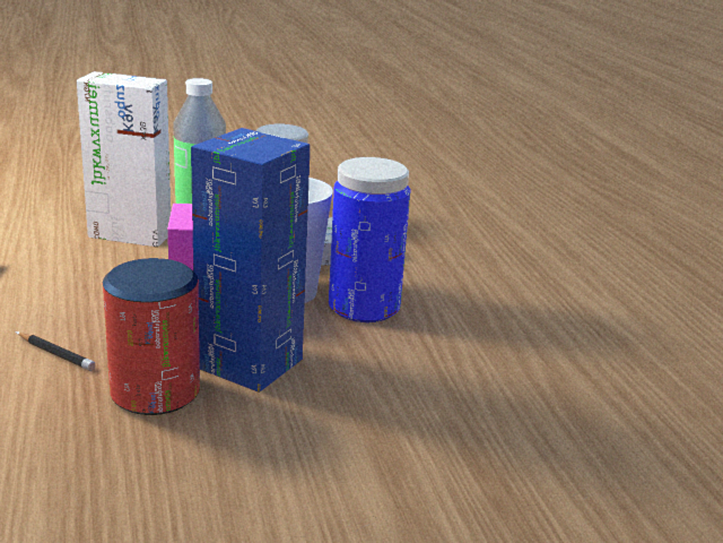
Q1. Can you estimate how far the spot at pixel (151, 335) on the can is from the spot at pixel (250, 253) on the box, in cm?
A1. 10 cm

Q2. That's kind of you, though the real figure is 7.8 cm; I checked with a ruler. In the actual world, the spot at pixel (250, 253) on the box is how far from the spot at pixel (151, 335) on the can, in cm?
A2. 7.8 cm

